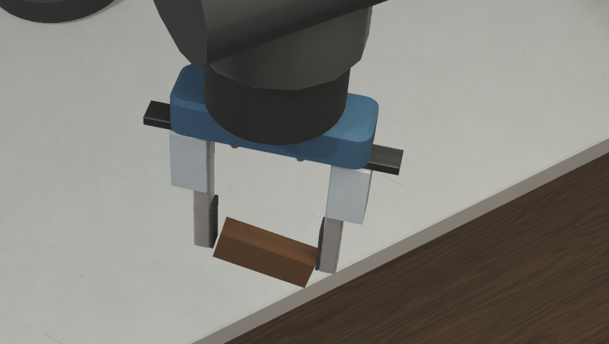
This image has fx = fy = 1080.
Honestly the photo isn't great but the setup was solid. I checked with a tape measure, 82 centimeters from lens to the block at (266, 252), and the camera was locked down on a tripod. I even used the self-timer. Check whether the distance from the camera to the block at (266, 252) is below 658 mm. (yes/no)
no
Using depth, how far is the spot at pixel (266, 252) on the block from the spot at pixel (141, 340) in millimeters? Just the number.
343
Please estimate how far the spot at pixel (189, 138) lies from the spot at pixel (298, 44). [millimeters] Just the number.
163
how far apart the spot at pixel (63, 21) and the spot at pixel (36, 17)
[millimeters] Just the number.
34
